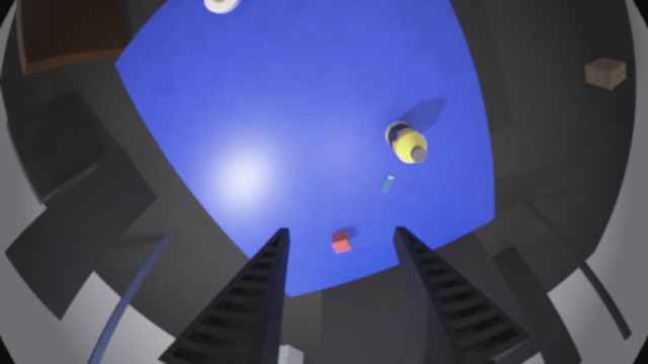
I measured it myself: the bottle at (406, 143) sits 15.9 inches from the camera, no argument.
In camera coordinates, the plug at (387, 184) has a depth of 22 inches.
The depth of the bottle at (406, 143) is 15.9 inches.
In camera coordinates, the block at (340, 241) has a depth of 23.9 inches.
